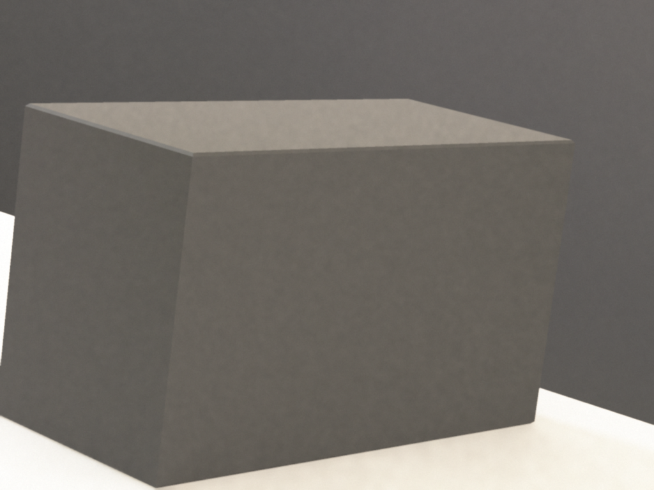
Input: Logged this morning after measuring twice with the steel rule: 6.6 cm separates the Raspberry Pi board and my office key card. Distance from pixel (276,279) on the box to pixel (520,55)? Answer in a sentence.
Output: They're about 35.3 cm apart.
